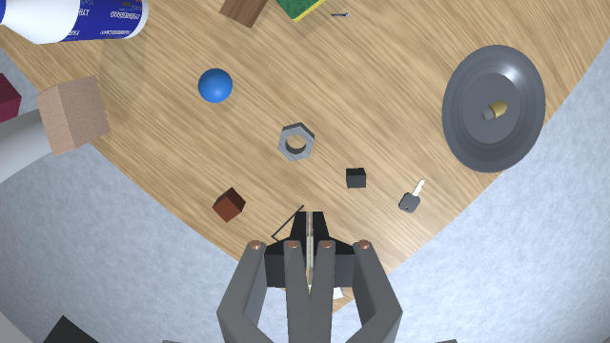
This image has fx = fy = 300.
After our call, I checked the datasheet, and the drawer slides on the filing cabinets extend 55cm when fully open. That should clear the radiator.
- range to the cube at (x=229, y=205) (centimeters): 36.7
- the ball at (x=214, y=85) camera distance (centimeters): 29.9
